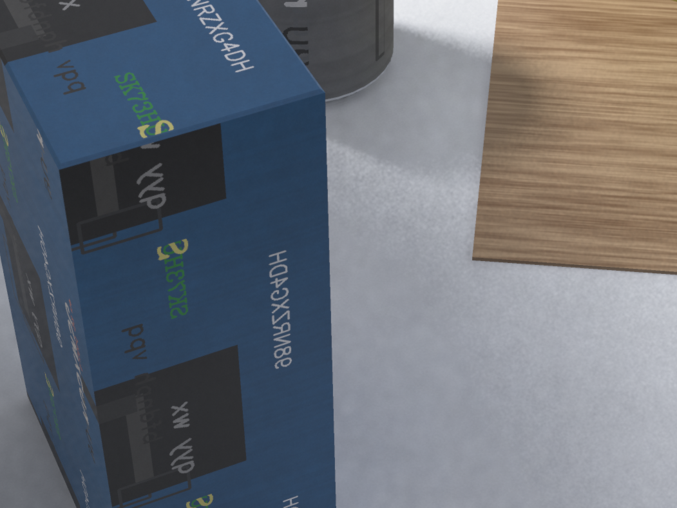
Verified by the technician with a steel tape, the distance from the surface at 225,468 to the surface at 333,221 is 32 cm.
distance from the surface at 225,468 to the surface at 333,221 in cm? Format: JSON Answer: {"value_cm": 32}
